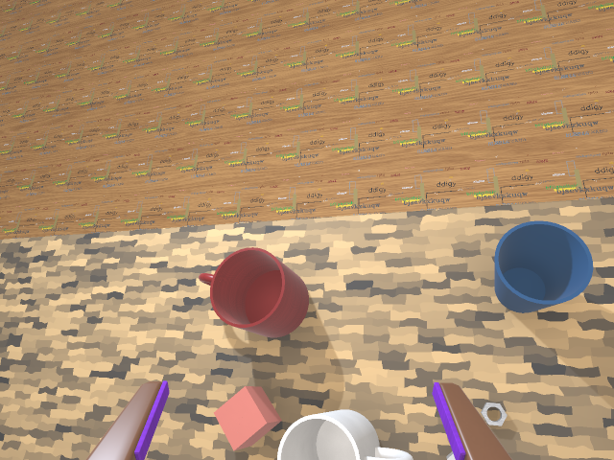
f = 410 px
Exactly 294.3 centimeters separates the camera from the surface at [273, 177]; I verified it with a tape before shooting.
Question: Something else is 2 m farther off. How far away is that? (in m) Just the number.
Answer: 4.943

